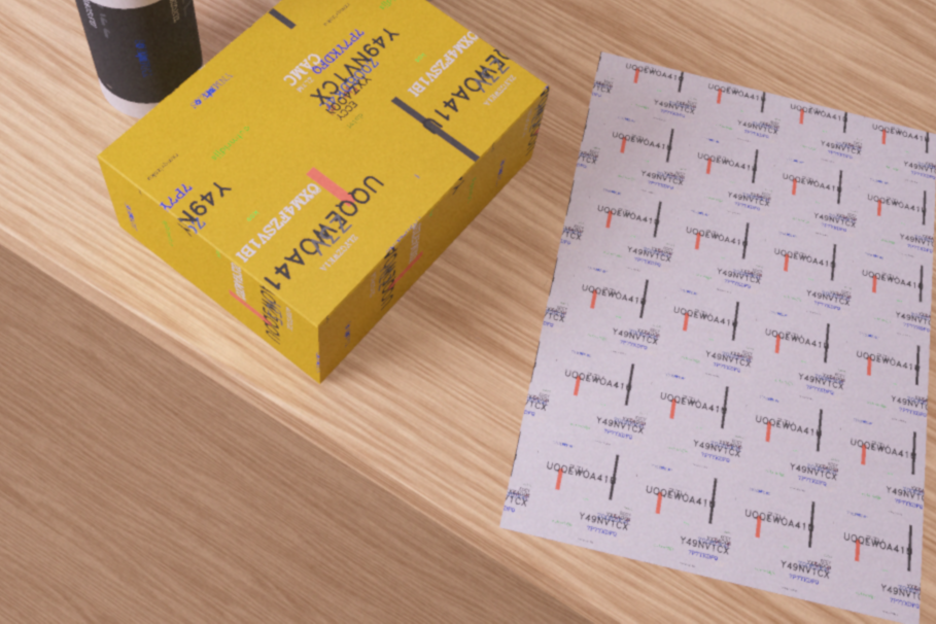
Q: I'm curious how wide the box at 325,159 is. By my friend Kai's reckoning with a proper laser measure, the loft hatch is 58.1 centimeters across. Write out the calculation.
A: Distance: about 61.7 cm
Endpoints: (195, 284), (446, 15)
Apparent span = sqrt((446 - 195)^2 + (284 - 15)^2) = 368 px
Focal length: about 1200 px
Real span = distance * apparent span / focal length = 61.7 * 368 / 1200 = 18.9 cm
